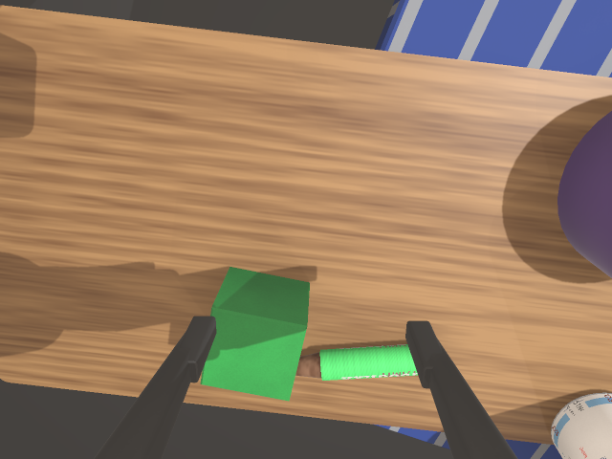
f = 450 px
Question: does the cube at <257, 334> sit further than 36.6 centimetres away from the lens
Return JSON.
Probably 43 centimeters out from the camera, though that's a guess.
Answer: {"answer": false}

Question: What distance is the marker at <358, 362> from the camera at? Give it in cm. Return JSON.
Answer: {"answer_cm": 25.3}

